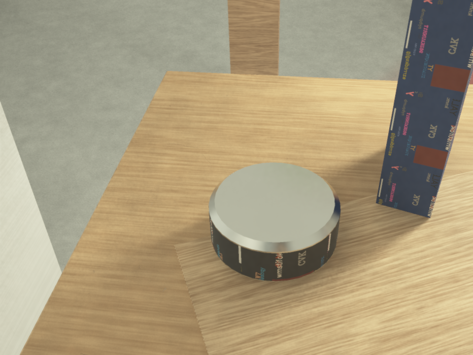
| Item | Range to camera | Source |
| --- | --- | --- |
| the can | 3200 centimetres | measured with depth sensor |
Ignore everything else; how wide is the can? 8 centimetres
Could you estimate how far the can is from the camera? 3200 centimetres can't be right. It looks like about 32.6 centimetres.
